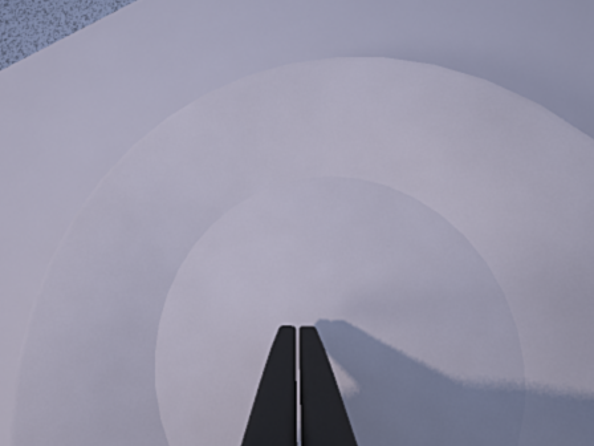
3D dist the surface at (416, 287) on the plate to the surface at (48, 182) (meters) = 0.21
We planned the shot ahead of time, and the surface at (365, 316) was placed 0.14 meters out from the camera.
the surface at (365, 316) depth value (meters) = 0.14
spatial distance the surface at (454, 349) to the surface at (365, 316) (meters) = 0.03
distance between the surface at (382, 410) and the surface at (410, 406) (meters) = 0.01
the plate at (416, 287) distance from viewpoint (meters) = 0.14
